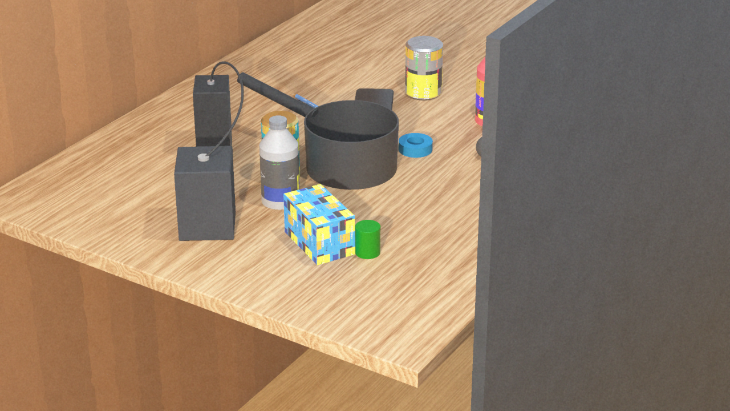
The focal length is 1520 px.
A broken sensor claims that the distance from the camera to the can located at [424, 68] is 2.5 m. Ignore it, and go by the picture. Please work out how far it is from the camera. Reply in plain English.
I'd estimate 3 m.

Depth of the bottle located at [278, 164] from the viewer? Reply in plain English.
Approximately 2.6 m.

